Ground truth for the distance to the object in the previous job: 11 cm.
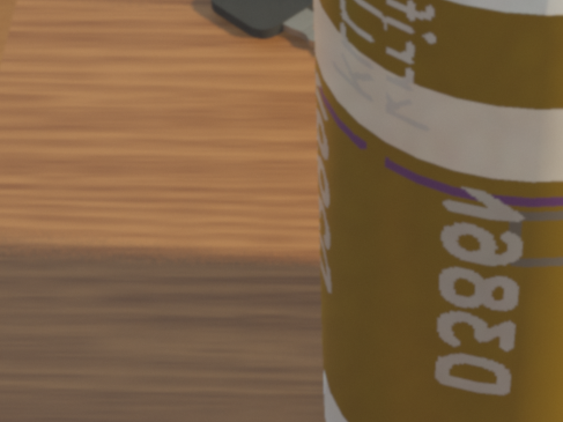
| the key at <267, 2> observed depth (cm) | 43 |
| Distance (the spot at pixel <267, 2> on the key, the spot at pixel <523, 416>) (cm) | 17 |
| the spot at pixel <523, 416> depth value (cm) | 29 |
